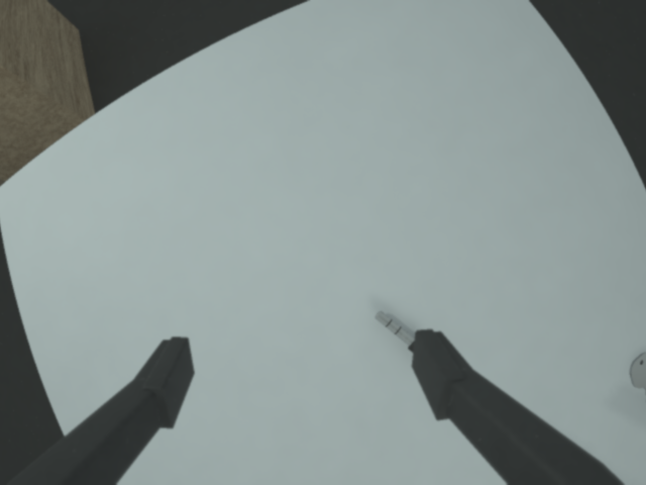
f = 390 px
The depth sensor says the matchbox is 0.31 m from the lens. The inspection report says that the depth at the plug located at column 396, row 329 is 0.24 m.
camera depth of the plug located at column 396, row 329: 0.24 m
